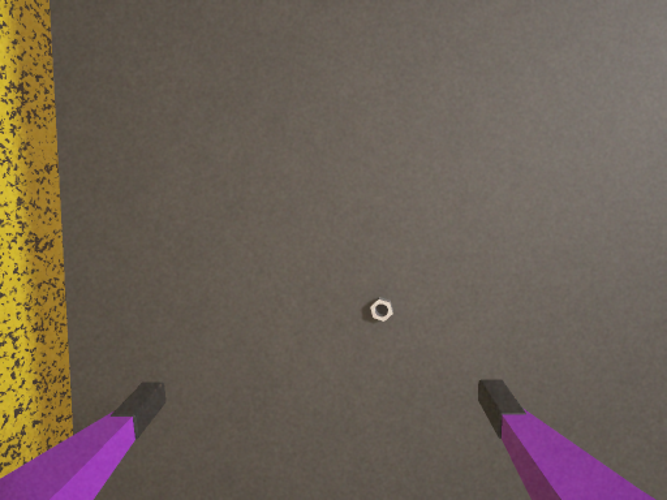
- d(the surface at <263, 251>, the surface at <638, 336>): 0.296 m
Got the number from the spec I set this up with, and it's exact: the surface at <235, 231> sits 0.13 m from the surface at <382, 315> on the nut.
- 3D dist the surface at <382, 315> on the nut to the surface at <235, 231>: 0.13 m
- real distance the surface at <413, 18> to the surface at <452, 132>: 0.081 m
